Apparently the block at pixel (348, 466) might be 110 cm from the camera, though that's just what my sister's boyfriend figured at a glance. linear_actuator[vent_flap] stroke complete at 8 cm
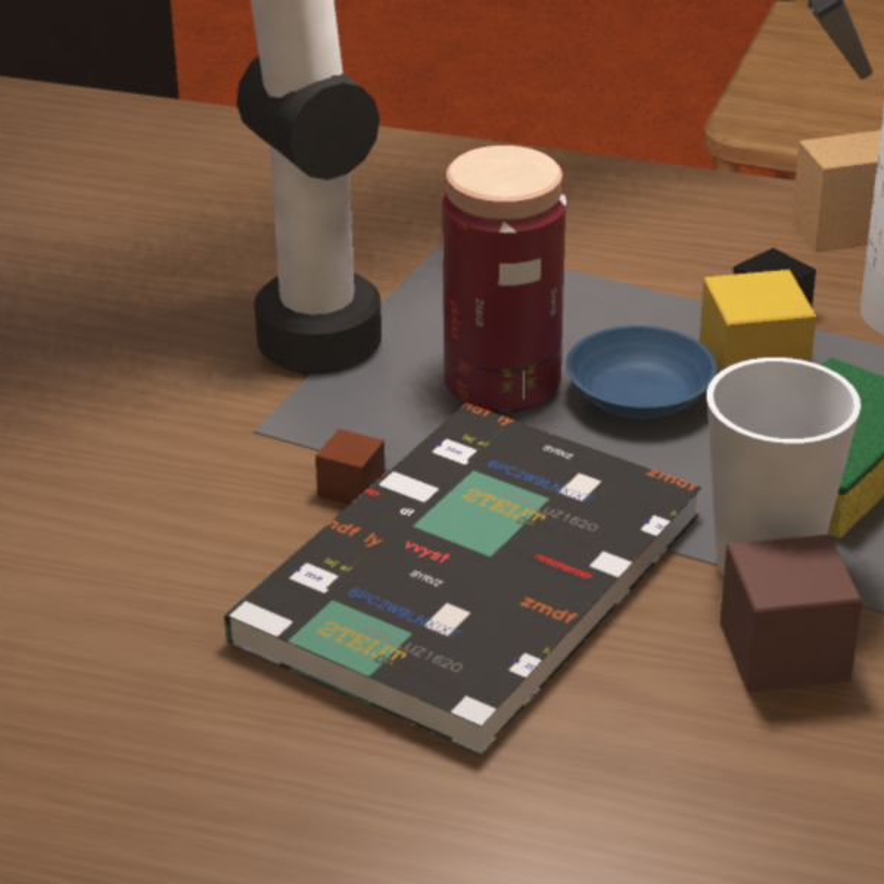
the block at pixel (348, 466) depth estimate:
115 cm
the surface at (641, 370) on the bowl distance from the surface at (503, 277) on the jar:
13 cm
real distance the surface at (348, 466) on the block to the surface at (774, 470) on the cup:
24 cm
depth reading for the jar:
118 cm
